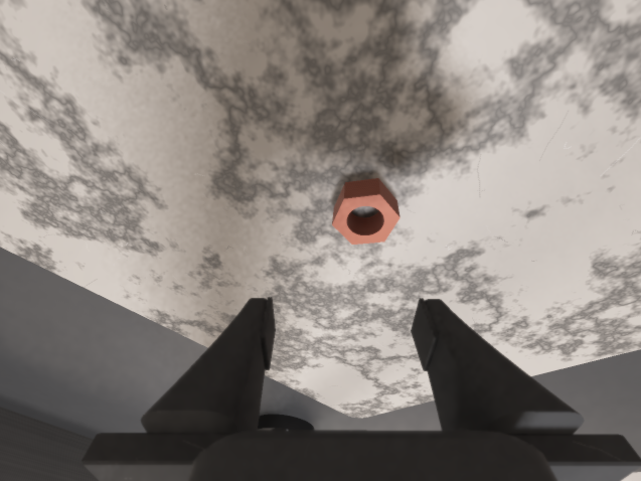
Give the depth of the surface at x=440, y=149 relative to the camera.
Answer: 152 mm
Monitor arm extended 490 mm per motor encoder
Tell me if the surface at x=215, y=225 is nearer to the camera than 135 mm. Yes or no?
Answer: No
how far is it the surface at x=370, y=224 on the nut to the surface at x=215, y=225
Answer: 101 mm
